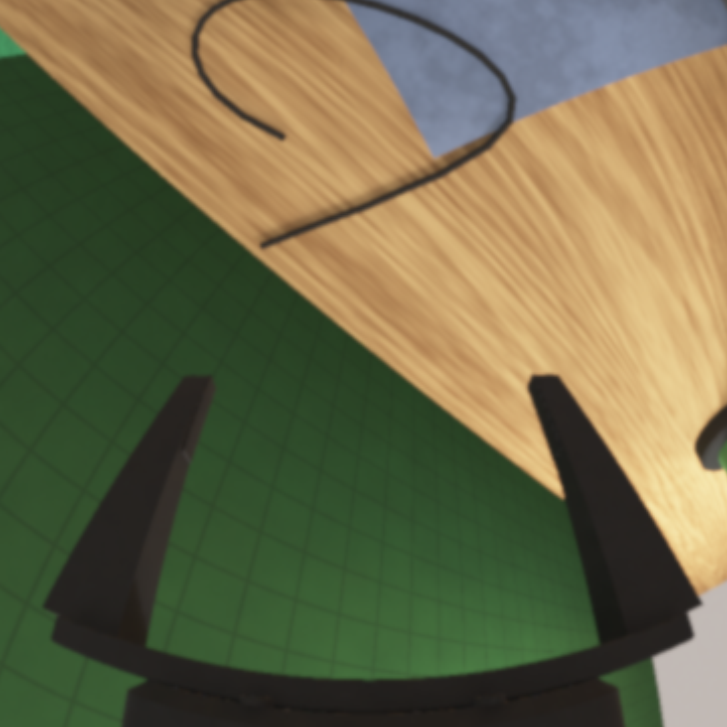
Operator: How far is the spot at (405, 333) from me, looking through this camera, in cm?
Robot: 23
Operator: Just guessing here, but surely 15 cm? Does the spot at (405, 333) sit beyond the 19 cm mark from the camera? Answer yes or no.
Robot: Yes
